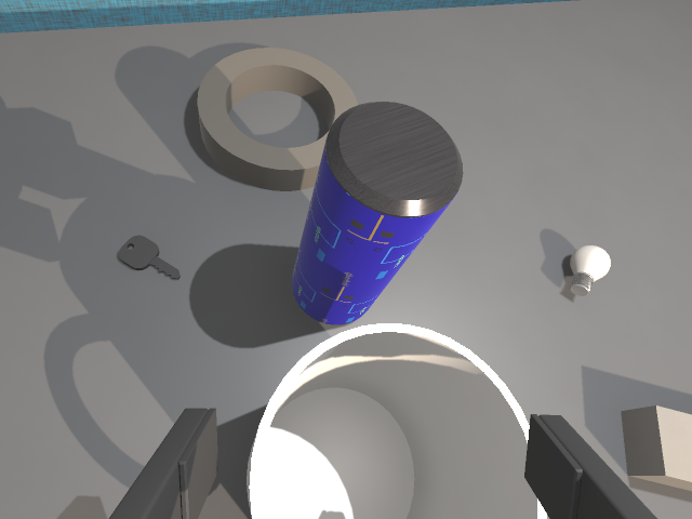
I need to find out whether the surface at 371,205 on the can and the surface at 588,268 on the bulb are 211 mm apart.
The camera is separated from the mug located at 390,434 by 241 mm.
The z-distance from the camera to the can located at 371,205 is 150 mm.
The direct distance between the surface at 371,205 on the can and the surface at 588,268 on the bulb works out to 220 mm.
